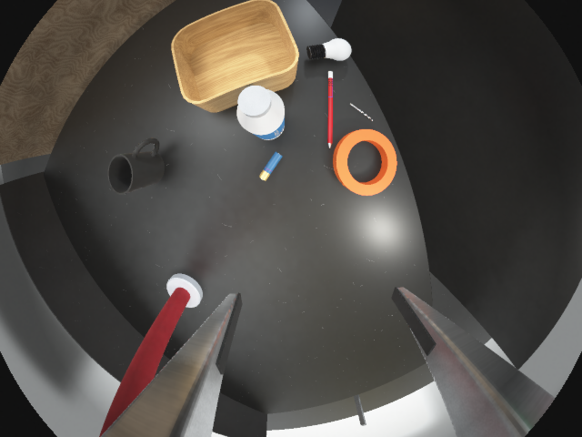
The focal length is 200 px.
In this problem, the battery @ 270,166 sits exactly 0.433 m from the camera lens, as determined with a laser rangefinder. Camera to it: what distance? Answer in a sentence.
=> The depth is 0.433 m.
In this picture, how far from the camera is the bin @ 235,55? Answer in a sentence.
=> That's 0.353 m.
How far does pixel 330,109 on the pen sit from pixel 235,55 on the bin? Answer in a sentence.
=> I get 0.273 m.
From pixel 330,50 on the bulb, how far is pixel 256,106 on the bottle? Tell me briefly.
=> Straight line: 0.286 m.
